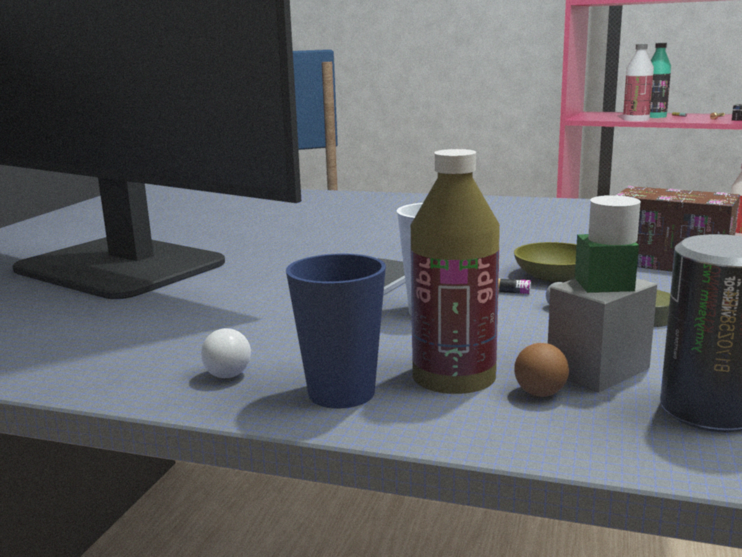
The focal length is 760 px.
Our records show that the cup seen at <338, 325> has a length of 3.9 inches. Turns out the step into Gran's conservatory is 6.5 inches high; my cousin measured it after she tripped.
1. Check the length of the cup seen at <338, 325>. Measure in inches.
3.9
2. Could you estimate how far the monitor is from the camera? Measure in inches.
27.1
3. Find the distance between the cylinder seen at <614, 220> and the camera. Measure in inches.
18.4
